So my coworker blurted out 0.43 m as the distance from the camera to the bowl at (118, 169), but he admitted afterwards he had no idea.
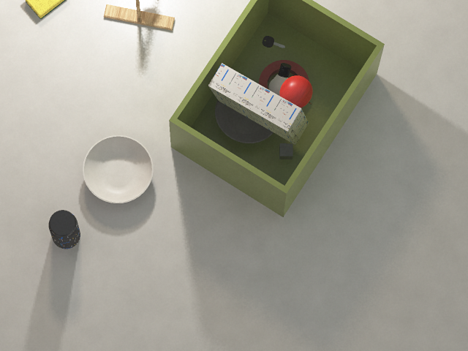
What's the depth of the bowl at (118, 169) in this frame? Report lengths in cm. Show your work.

Actual size ≈ 15.7 cm
Opposite edges: (82, 169), (153, 169)
Apparent size = 153 - 82 = 71 px
Focal length ≈ 2090 px
Depth = focal length * actual size / apparent size = 2090 * 15.7 / 71 = 462.2 cm
